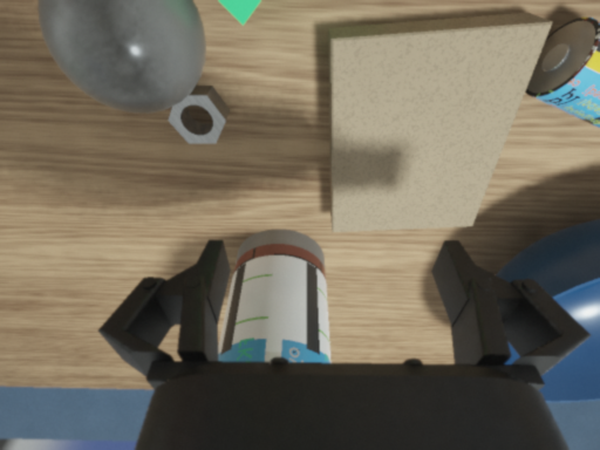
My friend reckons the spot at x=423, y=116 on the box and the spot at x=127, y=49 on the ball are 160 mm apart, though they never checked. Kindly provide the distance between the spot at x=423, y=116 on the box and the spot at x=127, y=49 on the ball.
Roughly 126 mm.

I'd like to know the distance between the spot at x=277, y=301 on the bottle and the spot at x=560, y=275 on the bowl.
Approximately 156 mm.

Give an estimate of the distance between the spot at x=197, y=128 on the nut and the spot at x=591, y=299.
I get 342 mm.

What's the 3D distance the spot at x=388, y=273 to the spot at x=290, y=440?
Somewhere around 217 mm.

